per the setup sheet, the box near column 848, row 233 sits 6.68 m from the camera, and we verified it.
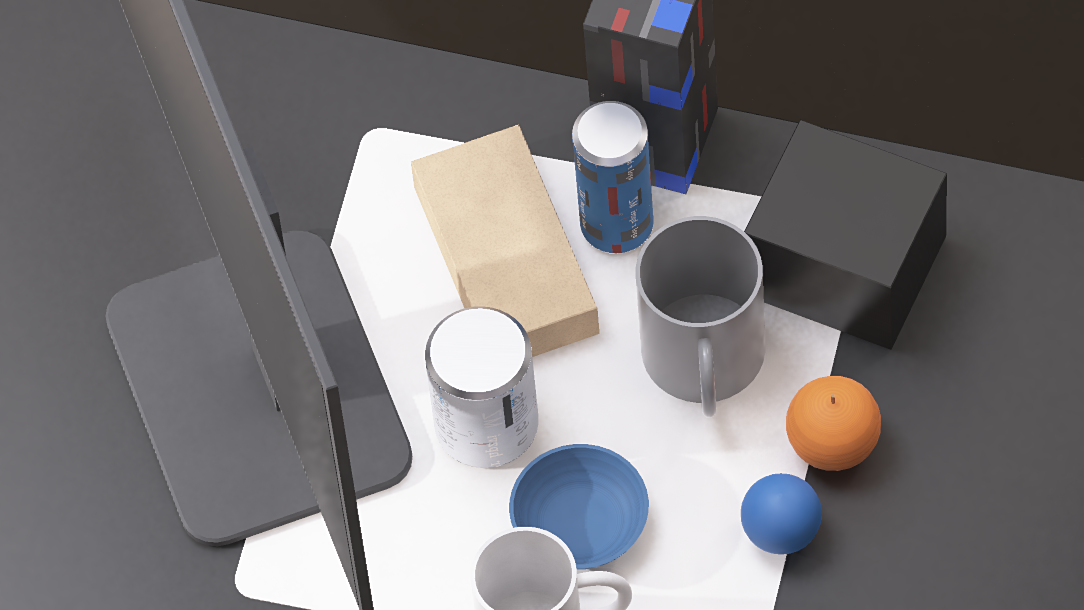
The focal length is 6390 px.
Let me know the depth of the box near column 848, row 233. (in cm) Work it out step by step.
Distance from the camera ~ 668.0 cm (from the question)
No estimate is needed, so the answer is 668.0 cm.
